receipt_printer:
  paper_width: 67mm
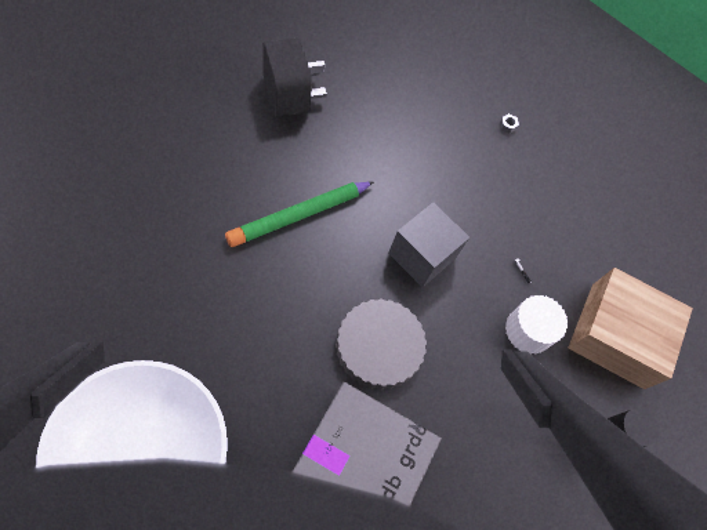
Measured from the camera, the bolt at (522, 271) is 459mm away.
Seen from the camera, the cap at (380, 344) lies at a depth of 412mm.
